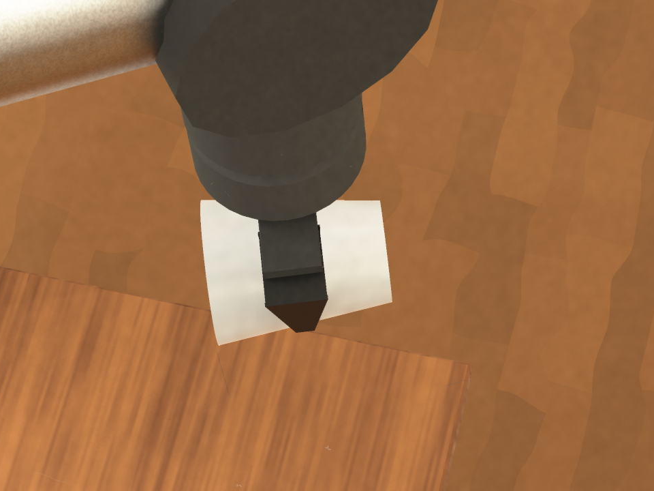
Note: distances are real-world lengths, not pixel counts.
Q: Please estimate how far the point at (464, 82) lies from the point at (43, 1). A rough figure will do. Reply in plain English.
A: My estimate is 145 cm.
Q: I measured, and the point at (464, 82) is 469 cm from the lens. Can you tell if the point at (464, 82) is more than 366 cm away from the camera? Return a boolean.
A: true
